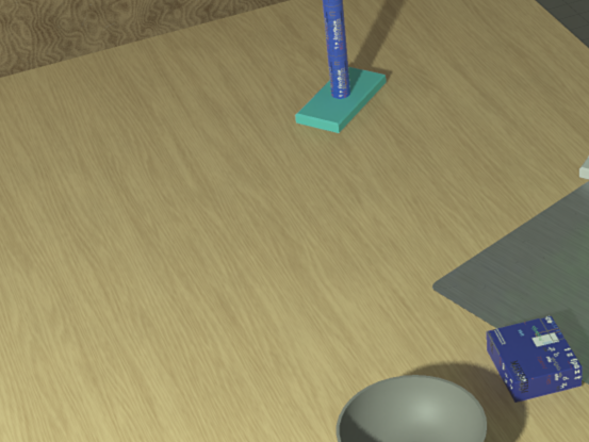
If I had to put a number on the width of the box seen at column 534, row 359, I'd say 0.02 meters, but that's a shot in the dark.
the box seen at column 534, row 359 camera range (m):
1.52
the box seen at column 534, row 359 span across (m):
0.07
